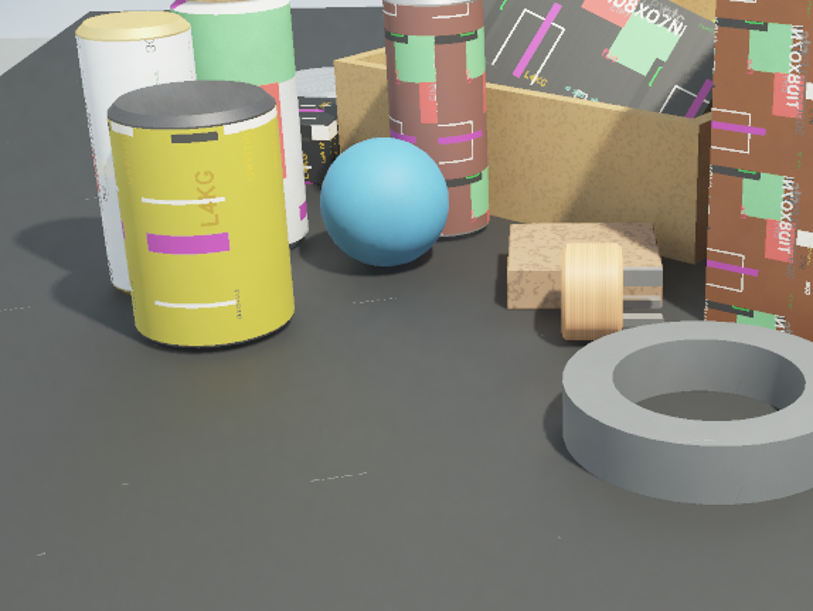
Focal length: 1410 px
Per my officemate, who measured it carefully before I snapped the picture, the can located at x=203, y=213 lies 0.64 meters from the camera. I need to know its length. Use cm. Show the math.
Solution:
Distance ~ 64.0 cm (as stated)
Opposite edges: (187, 81), (221, 349)
Size in the image = sqrt((221 - 187)**2 + (349 - 81)**2) = 270 px
Real size = distance * size in the image / focal length = 64.0 * 270 / 1410 = 12.3 cm
